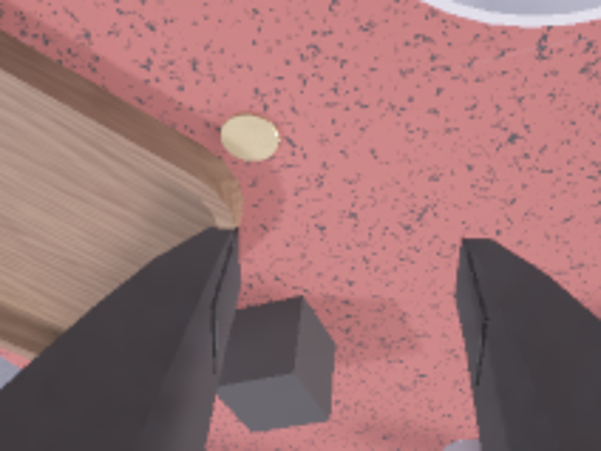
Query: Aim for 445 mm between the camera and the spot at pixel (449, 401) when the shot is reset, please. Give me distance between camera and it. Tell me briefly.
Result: 330 mm, roughly.
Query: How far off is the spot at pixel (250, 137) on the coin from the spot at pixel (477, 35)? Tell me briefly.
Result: Looks like 81 mm.
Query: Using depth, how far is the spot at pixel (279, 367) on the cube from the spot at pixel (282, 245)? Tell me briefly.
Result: Looks like 46 mm.
